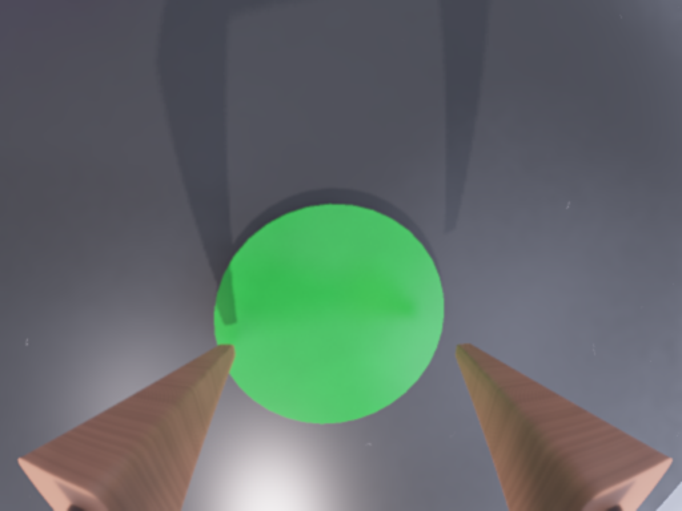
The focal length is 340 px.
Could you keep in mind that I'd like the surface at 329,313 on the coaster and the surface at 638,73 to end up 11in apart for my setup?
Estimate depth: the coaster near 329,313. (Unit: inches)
5.1

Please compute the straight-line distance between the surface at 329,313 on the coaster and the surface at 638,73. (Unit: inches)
10.8

